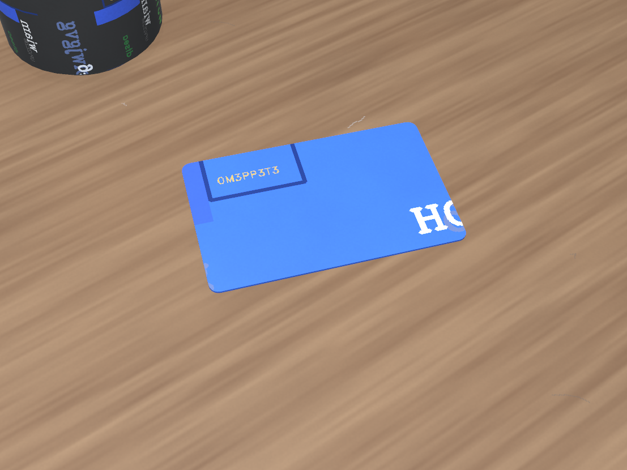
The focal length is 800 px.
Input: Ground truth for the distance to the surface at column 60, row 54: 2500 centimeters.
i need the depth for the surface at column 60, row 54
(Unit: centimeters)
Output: I think there's been a mix-up: it looks like 28.8 centimeters, not 2500 centimeters.
